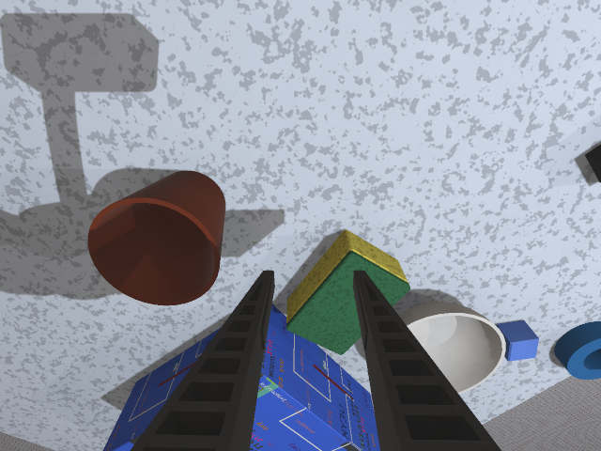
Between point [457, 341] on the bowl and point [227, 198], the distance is 10.2 in.
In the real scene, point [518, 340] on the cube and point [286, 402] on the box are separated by 8.6 in, point to point.
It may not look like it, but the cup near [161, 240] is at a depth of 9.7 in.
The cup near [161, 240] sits 9.7 in from the camera.
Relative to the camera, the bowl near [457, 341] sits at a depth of 12.7 in.
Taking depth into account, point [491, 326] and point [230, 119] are 10.3 in apart.
